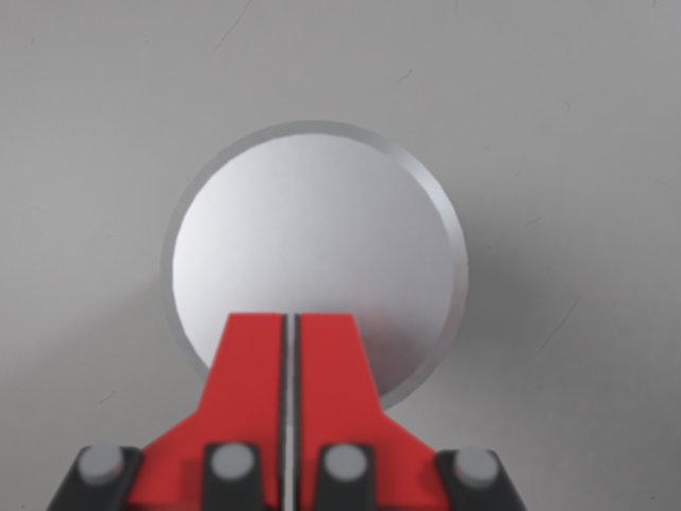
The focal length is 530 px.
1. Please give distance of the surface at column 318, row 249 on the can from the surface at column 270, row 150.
Approximately 23 millimetres.
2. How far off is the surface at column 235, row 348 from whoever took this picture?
Approximately 82 millimetres.
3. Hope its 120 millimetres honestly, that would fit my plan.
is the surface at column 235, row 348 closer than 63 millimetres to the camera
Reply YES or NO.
NO.
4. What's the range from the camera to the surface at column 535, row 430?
Approximately 234 millimetres.
